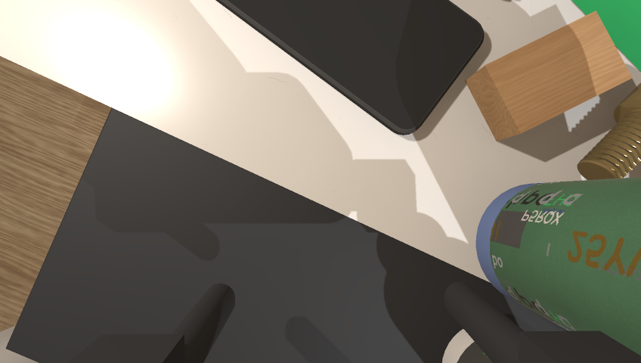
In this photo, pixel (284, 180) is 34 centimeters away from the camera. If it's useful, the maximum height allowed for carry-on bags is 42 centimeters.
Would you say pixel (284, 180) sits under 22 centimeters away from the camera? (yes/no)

No.

